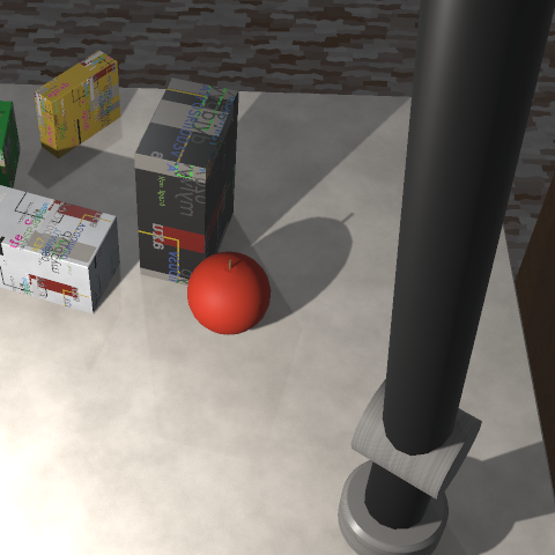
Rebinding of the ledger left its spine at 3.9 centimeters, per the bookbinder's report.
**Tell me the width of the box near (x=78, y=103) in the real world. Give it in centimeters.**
9.8 centimeters

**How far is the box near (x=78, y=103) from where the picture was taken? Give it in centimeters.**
111 centimeters

